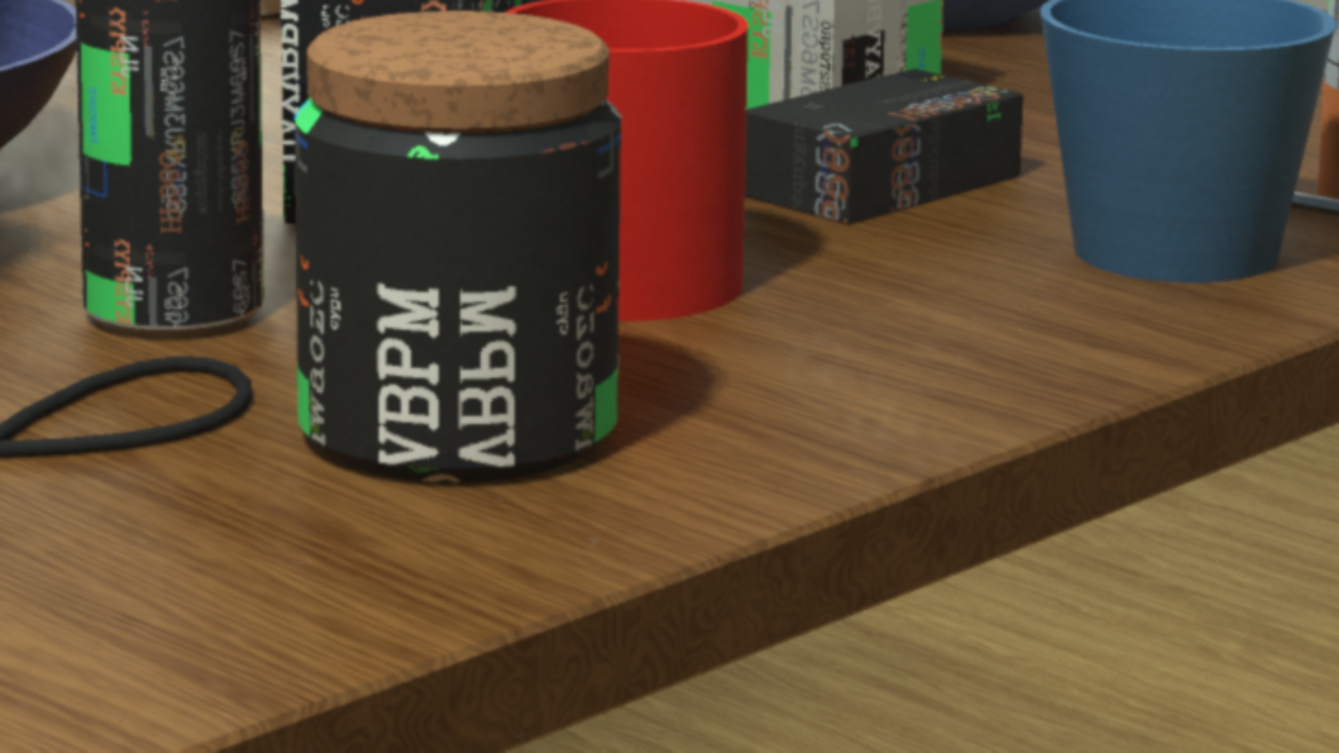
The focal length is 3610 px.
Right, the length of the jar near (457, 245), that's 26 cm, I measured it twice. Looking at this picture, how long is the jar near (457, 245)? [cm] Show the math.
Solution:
Physical span ≈ 26.0 cm, as given
There's nothing to calculate: the length is 26.0 cm.
